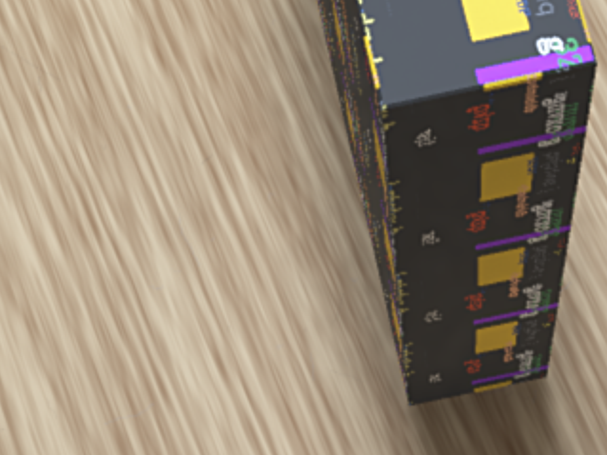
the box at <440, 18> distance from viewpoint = 48.2 cm
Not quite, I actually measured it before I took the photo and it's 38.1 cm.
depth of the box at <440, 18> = 38.1 cm
